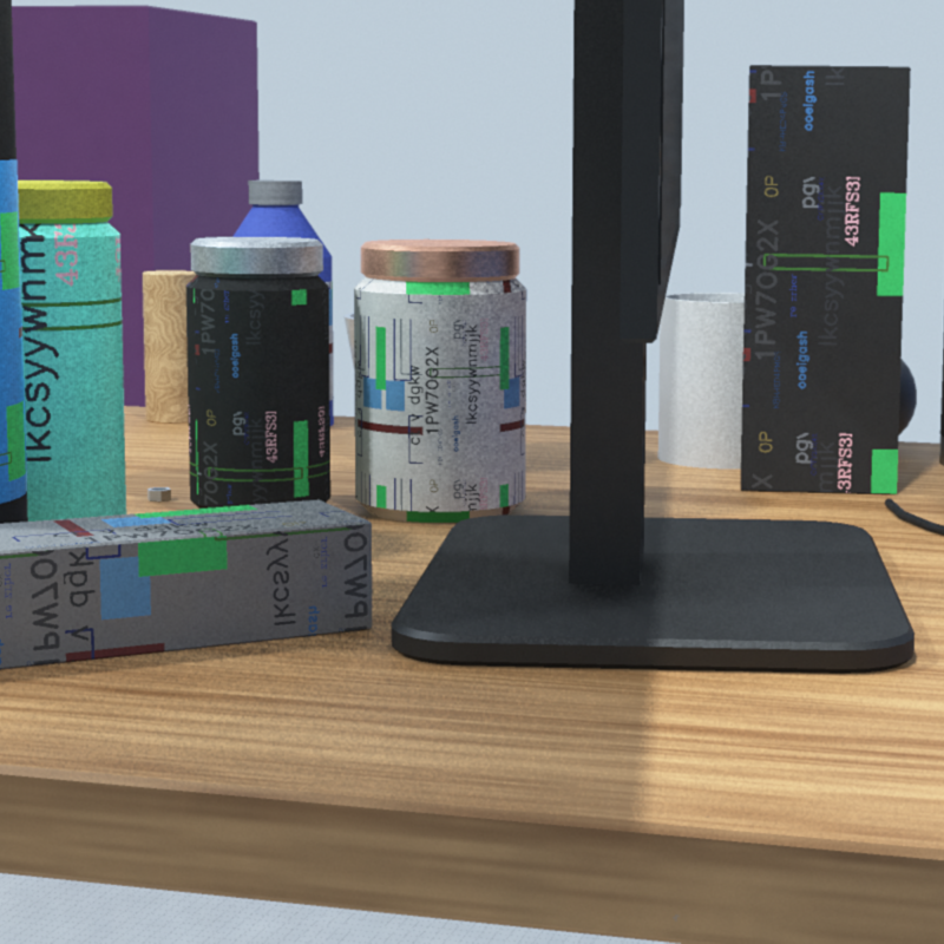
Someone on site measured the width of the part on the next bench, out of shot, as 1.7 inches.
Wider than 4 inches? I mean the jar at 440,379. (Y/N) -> N
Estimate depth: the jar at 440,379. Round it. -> 35 inches
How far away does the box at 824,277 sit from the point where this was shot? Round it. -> 39 inches
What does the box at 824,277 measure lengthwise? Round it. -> 8 inches
